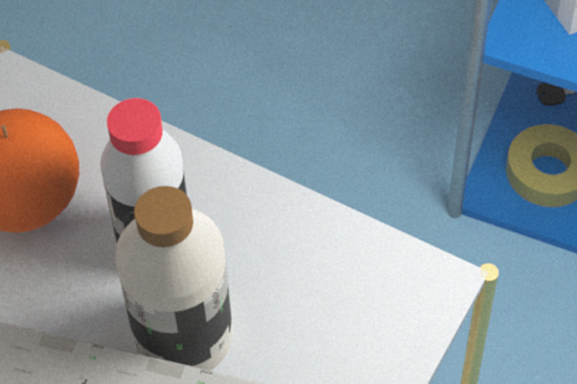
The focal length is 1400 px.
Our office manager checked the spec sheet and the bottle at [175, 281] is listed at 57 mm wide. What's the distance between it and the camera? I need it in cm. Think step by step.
Real size ≈ 5.7 cm (given)
Endpoints: (121, 285), (226, 273)
Size in the image = sqrt((226 - 121)^2 + (285 - 273)^2) = 106 px
Distance = focal length * real size / size in the image = 1400 * 5.7 / 106 = 75.3 cm
